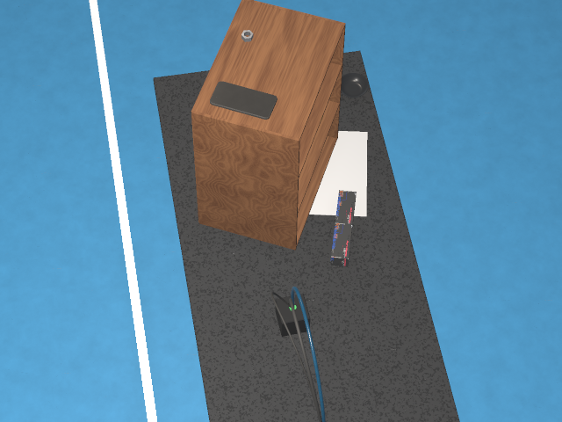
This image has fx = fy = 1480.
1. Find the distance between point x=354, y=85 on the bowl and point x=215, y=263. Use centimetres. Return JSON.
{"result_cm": 69}
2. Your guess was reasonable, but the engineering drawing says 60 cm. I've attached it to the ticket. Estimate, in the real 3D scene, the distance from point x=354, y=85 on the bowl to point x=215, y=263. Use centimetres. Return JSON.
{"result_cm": 60}
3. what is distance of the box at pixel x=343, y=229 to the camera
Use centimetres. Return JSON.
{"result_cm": 332}
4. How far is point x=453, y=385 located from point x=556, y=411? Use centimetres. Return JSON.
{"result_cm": 28}
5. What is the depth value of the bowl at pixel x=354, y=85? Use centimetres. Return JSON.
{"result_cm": 359}
